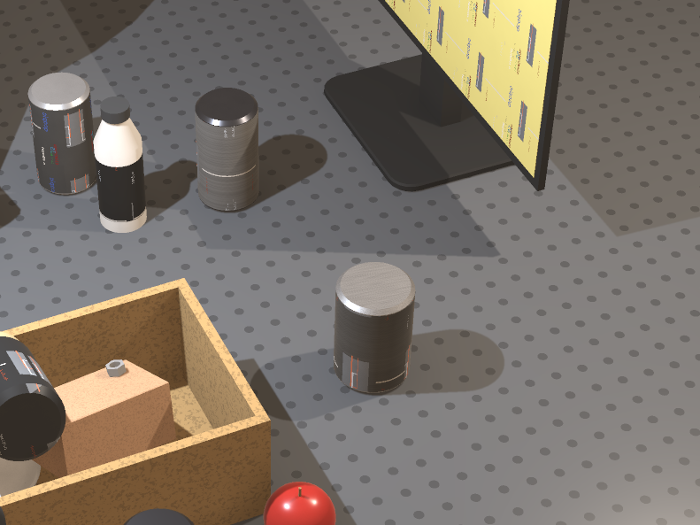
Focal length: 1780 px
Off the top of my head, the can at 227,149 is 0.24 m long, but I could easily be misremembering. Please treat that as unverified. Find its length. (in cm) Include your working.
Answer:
Distance ≈ 189.2 cm
Edge pixels: (226, 88), (227, 211)
Size in the image = sqrt((227 - 226)^2 + (211 - 88)^2) = 123 px
True size = distance * size in the image / focal length = 189.2 * 123 / 1780 = 13.1 cm
